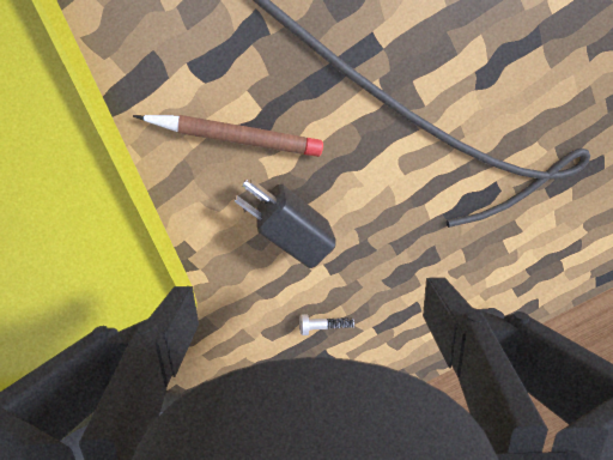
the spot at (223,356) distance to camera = 28.9 cm
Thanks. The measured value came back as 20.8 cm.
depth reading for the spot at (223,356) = 20.8 cm
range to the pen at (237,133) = 14.3 cm
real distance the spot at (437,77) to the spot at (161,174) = 12 cm
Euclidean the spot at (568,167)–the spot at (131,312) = 22.4 cm
